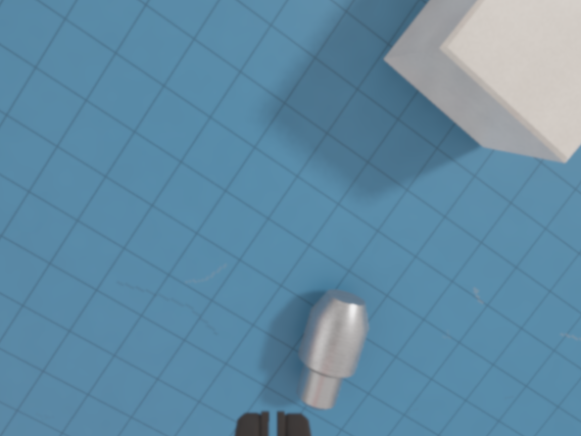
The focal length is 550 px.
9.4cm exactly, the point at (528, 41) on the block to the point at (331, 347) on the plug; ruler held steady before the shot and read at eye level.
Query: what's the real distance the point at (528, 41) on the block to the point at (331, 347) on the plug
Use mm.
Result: 94 millimeters
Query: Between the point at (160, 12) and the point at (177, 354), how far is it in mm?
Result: 102 millimeters
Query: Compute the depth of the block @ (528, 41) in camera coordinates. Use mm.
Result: 123 millimeters
